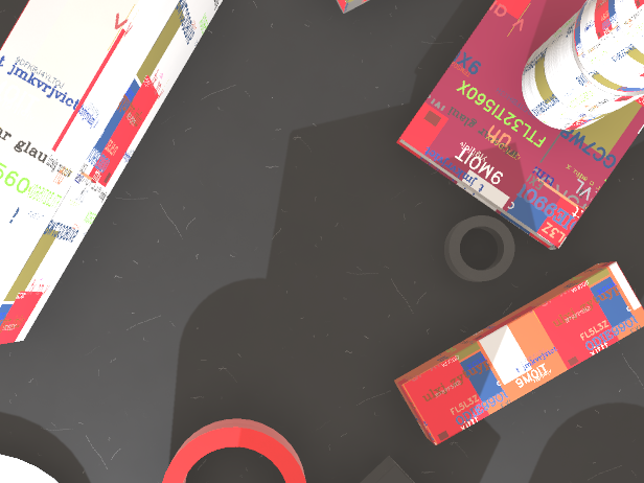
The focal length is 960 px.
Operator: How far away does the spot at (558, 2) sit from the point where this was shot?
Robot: approximately 71.2 cm
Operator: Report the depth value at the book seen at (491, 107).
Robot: approximately 70.5 cm
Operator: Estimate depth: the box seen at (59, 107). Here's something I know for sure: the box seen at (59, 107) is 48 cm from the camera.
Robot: 48 cm
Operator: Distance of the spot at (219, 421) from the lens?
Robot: approximately 64.7 cm
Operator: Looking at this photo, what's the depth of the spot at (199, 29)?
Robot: approximately 64.8 cm
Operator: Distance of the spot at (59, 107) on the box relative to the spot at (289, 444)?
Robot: approximately 28.4 cm
